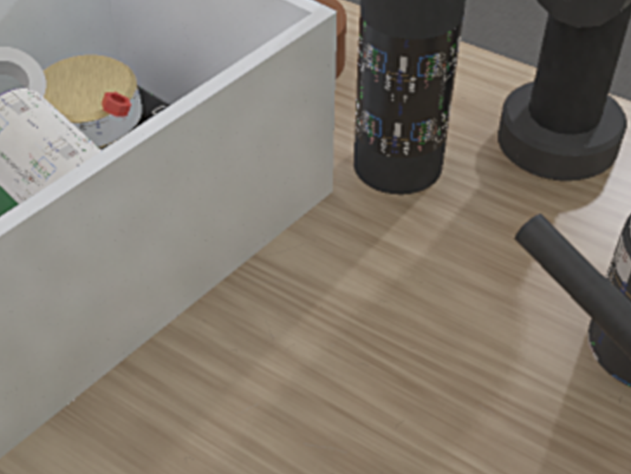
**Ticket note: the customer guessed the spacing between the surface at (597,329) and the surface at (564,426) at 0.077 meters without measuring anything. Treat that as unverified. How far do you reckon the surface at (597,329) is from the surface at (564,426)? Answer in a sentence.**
Measured in 3D, the distance from the surface at (597,329) to the surface at (564,426) is 0.071 meters.

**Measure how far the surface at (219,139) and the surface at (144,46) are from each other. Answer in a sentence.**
The segment joining the surface at (219,139) and the surface at (144,46) has a length of 0.247 meters.

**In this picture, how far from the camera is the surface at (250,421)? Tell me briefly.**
The surface at (250,421) is at a depth of 0.629 meters.

